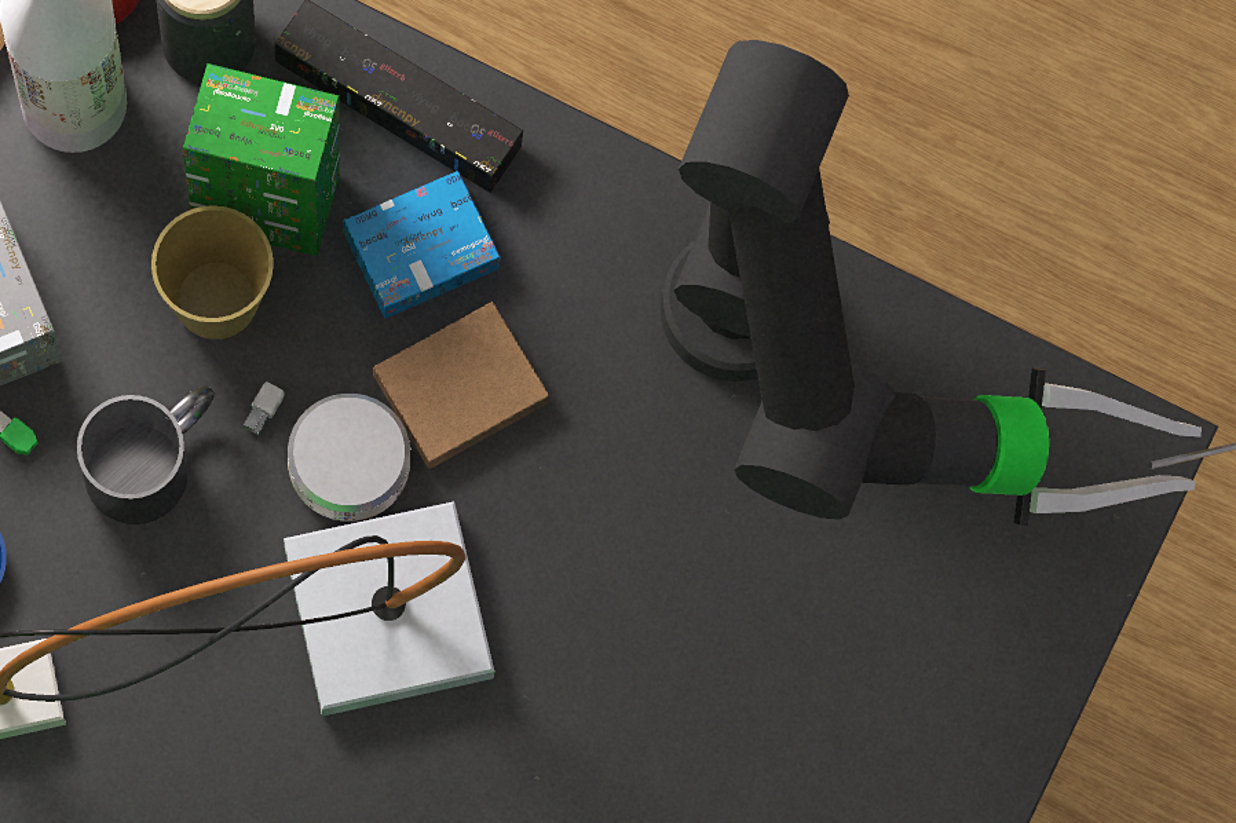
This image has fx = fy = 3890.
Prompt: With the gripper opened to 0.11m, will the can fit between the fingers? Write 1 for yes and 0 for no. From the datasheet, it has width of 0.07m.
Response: 1

